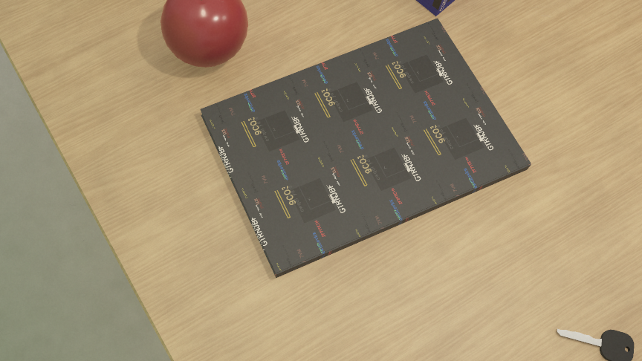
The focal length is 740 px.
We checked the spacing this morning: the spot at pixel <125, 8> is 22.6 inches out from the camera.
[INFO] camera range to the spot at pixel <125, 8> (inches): 22.6
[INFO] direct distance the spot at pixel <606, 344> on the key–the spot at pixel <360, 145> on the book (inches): 8.1
